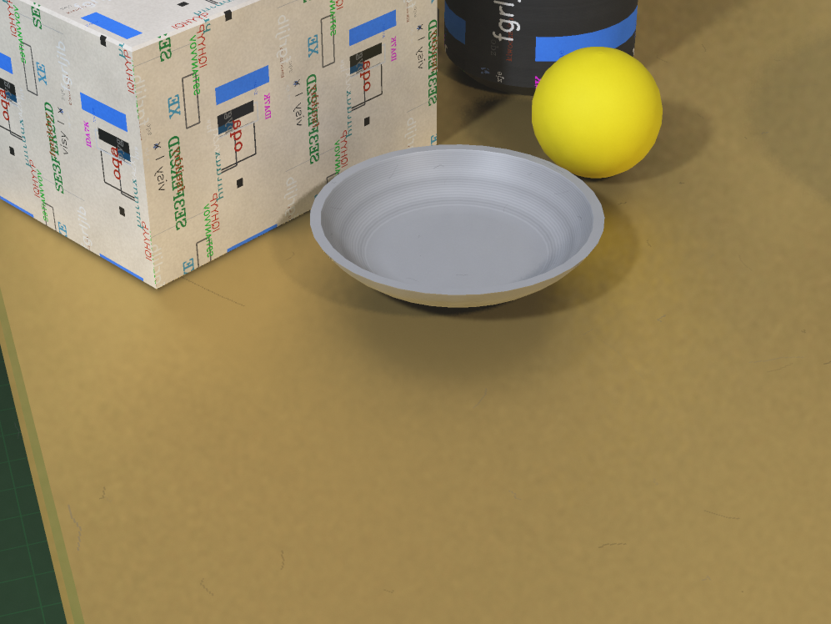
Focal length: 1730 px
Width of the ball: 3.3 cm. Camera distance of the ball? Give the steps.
Real size ≈ 3.3 cm (your figure)
Edges: (550, 158), (642, 66)
Size in pixels = √((642 − 550)² + (158 − 66)²) = 130 px
Depth = focal length × real size ÷ size in pixels = 1730 × 3.3 ÷ 130 = 43.9 cm
